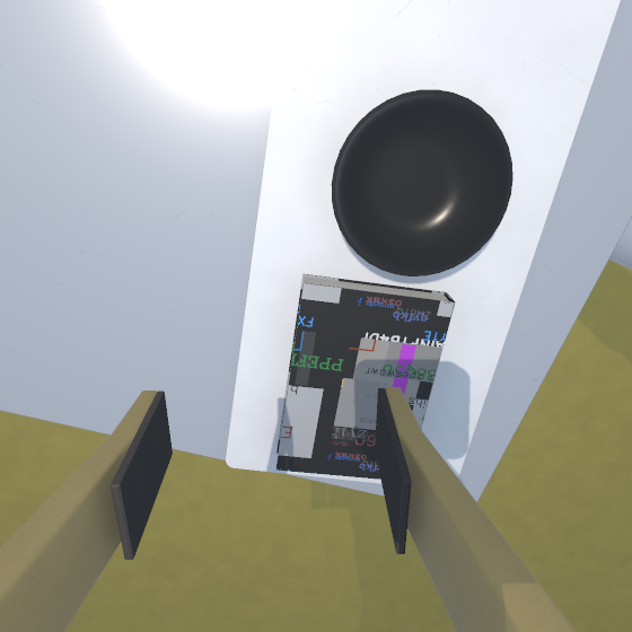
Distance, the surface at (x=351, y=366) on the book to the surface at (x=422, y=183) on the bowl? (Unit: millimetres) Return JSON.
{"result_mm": 154}
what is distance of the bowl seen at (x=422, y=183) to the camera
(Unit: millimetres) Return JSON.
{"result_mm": 388}
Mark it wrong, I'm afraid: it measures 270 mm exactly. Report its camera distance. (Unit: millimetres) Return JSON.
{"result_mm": 270}
